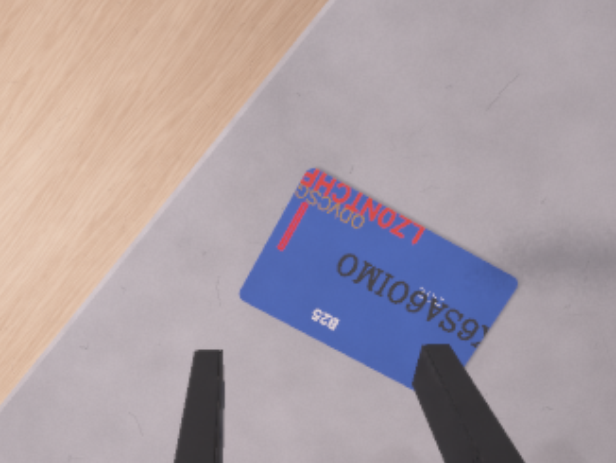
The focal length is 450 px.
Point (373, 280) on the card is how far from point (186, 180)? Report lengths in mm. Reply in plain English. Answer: Estimated: 76 mm.
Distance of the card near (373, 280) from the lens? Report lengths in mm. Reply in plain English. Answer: Close to 165 mm.
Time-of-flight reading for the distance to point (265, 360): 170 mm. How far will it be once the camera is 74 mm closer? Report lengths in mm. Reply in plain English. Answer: It works out to 96 mm.
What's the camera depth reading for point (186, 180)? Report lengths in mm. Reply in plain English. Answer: It's 157 mm away.
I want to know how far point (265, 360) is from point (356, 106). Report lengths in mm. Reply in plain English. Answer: I get 98 mm.
